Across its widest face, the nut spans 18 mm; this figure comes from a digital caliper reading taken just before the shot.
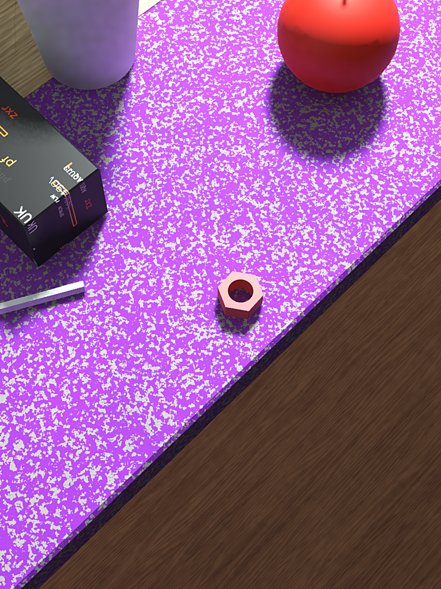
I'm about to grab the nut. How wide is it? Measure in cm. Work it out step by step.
True size = 1.8 cm (from the question)
No estimate is needed, so the answer is 1.8 cm.
